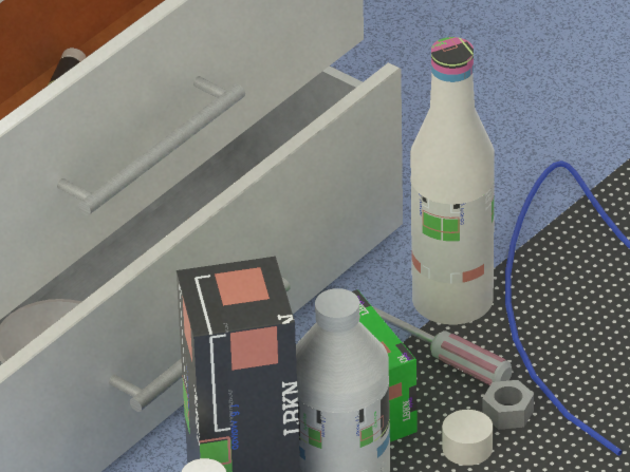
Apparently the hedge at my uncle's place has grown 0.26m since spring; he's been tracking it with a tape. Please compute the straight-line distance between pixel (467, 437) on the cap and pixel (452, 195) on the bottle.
0.18m
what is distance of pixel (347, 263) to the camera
3.04m
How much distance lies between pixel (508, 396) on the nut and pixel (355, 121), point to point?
0.23m
